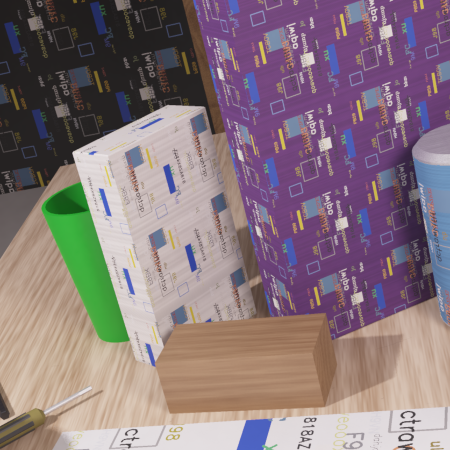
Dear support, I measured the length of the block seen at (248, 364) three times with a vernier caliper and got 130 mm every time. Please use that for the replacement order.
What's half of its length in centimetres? 6.5 cm
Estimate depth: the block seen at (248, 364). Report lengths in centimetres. 71.4 cm
